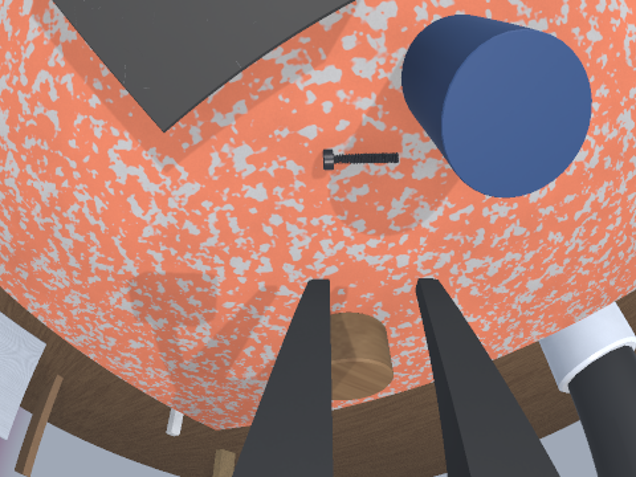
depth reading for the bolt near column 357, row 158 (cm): 11.8
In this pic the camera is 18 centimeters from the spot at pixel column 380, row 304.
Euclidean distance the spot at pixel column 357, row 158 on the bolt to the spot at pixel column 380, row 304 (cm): 9
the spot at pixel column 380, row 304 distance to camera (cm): 18
